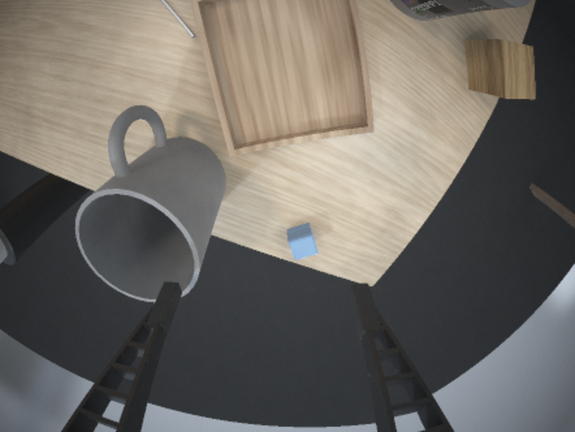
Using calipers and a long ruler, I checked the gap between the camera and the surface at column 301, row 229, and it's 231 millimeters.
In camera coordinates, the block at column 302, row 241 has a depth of 221 millimeters.
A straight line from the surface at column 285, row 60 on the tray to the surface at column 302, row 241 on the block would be 148 millimeters long.
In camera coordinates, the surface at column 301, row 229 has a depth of 231 millimeters.
